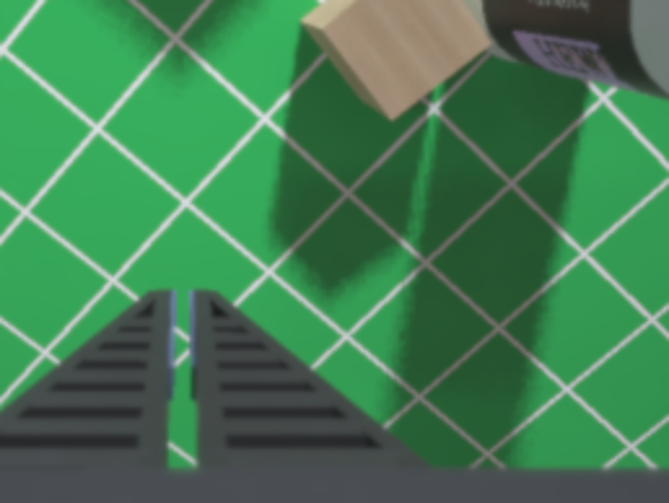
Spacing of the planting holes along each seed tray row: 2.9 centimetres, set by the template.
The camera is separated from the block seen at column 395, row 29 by 16.6 centimetres.
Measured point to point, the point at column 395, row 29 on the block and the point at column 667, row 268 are 14.2 centimetres apart.
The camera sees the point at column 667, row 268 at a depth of 25.4 centimetres.
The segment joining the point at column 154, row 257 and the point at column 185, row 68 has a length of 6.5 centimetres.
